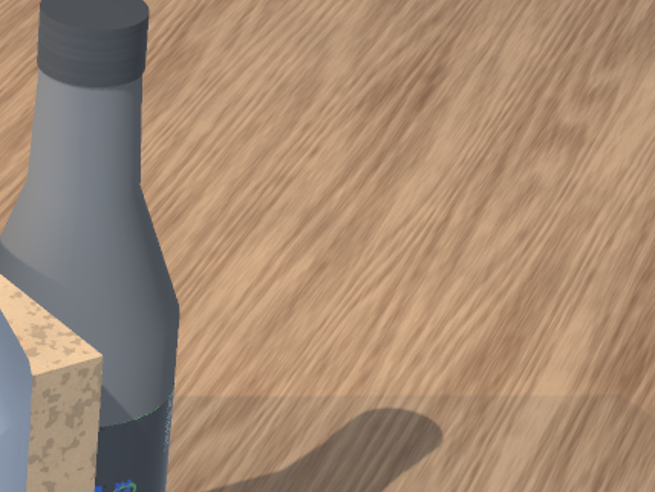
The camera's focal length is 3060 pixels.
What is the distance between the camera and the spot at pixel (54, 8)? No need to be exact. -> 83 centimeters.
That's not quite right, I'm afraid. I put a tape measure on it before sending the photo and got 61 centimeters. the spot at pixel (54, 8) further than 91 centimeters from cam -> No.
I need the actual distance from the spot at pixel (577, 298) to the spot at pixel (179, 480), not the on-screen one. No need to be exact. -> 16 centimeters.
